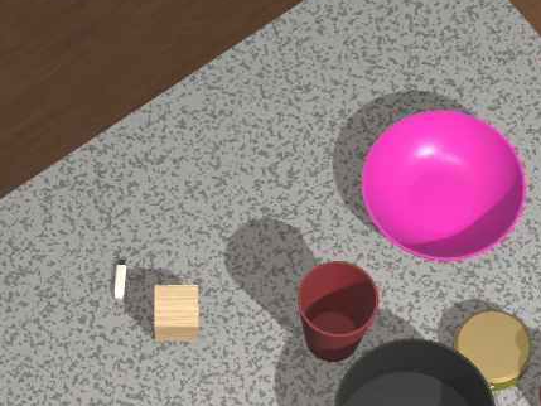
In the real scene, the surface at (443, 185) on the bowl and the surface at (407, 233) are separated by 0.07 m, point to point.
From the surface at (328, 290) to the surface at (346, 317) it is 0.06 m.
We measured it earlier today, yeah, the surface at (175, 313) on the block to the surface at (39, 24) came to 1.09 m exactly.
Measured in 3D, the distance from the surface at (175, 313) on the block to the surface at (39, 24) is 1.09 m.
